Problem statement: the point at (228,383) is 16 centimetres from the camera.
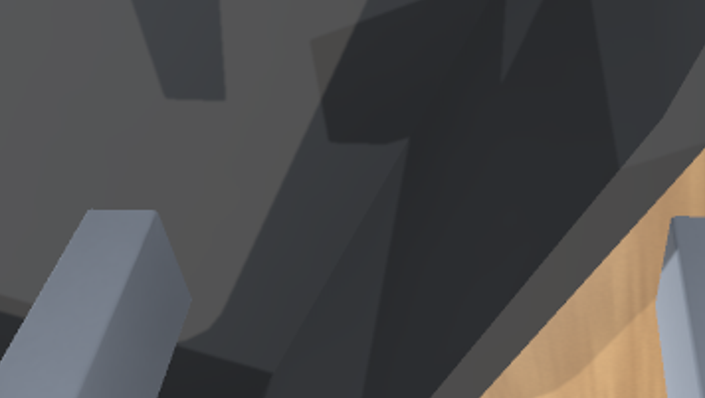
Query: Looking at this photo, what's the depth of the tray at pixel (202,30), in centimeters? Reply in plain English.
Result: The depth of the tray at pixel (202,30) is 10.5 centimetres.
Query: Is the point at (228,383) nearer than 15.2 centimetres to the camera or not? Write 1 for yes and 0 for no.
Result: 0
